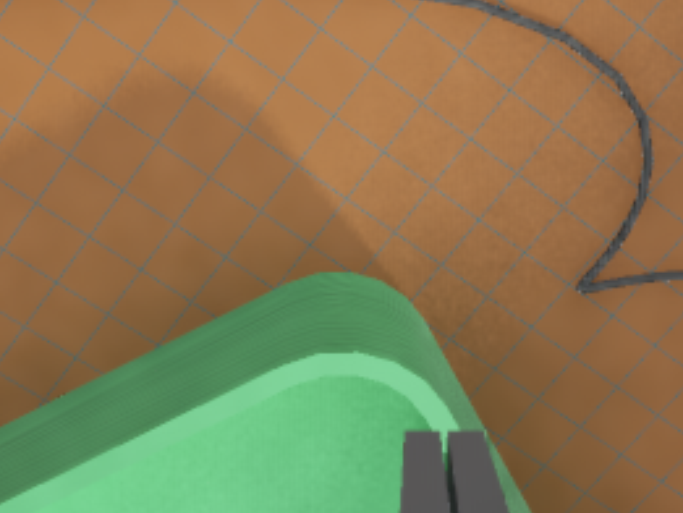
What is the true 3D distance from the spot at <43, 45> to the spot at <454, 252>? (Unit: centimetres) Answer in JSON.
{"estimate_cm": 15.1}

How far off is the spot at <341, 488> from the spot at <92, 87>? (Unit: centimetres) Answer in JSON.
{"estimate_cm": 17}

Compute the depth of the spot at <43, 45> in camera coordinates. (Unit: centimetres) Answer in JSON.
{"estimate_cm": 25.9}

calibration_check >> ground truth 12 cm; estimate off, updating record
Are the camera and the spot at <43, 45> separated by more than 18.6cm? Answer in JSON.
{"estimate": false}

